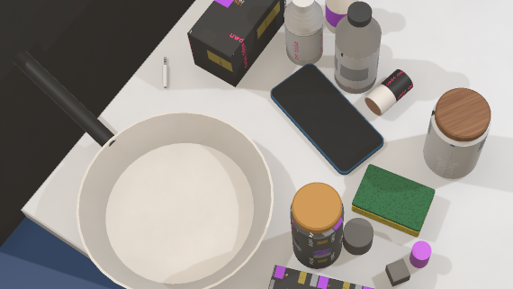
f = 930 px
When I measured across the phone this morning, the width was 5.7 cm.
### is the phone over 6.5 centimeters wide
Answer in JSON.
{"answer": false}

